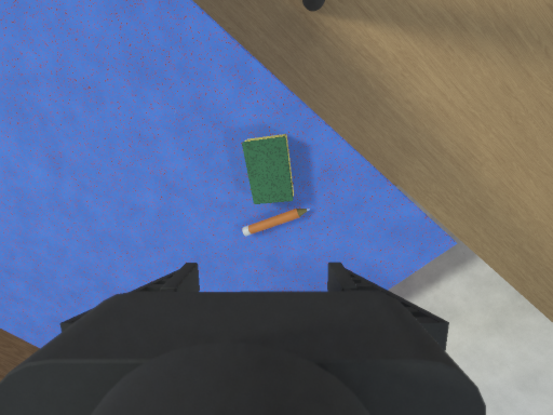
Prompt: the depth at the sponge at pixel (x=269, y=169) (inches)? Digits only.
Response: 14.9

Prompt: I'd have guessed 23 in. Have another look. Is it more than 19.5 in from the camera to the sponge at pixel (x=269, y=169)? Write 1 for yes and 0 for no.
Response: 0

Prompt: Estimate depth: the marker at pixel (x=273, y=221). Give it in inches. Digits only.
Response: 17.2

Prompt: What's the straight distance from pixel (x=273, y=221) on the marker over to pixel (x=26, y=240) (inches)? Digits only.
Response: 23.5

